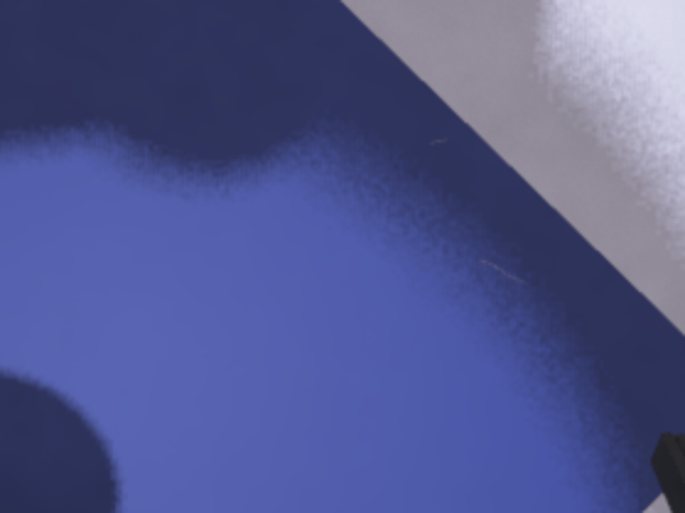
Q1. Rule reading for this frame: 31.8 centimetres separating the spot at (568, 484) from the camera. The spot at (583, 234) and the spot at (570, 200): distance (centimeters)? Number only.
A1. 1.3

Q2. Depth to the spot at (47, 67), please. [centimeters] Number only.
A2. 23.8

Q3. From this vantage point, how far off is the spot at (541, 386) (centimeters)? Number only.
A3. 30.4

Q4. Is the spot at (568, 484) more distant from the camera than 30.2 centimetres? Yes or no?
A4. yes

